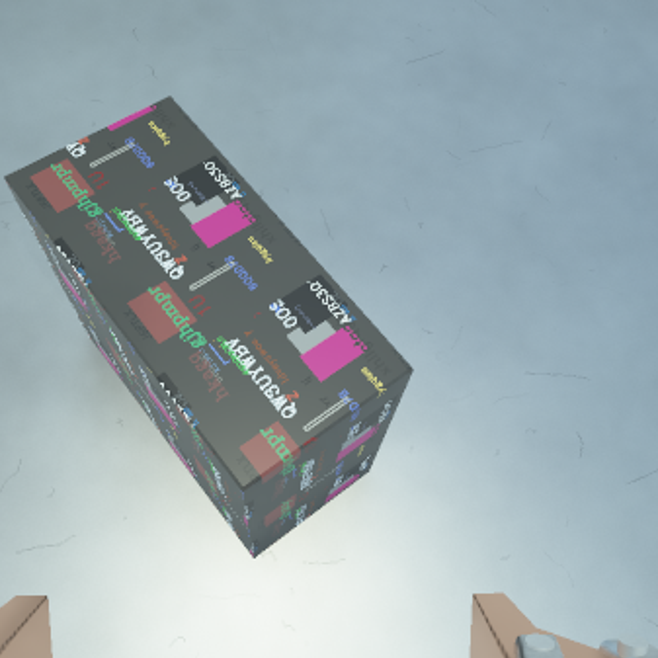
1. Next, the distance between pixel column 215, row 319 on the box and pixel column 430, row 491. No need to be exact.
Approximately 12 centimeters
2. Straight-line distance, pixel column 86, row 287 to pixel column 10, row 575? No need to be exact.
Approximately 12 centimeters
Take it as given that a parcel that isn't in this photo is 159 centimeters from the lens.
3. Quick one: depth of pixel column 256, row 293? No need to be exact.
Approximately 19 centimeters
